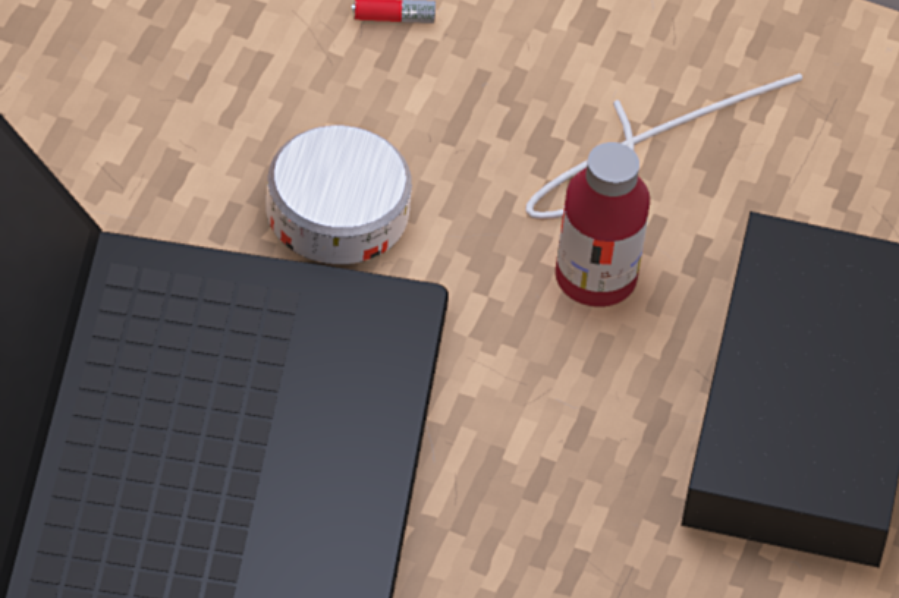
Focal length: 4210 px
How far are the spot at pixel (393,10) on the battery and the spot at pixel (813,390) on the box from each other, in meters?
0.39 m
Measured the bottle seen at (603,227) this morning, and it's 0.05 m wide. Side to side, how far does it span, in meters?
0.05 m
